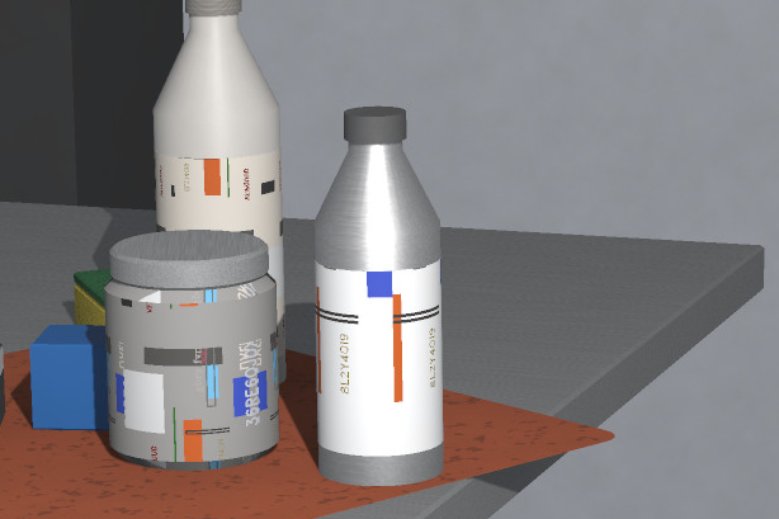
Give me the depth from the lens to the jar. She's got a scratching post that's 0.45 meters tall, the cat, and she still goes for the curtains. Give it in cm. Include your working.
Real span ≈ 12.5 cm
Edges: (188, 230), (195, 469)
Apparent span = √((195 − 188)² + (469 − 230)²) = 239 px
Focal length ≈ 3540 px
Depth = focal length × real span ÷ apparent span = 3540 × 12.5 ÷ 239 = 185.1 cm
